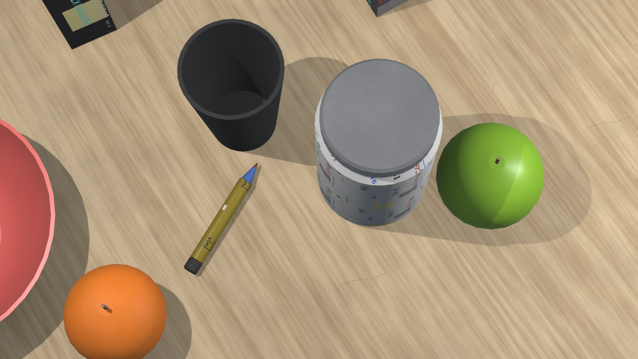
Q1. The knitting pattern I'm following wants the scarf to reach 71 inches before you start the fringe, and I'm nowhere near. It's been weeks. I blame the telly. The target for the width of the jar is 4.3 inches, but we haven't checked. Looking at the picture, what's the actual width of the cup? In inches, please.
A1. I'd estimate 2.8 inches.

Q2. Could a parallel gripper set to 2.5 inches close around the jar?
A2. No

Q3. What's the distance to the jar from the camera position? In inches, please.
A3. About 26.9 inches from the camera.

